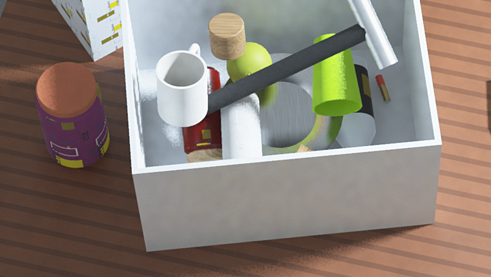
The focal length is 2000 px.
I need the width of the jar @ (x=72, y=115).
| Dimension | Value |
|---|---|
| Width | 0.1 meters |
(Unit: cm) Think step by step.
Real size = 10.0 cm (as stated)
Answer: 10.0 cm
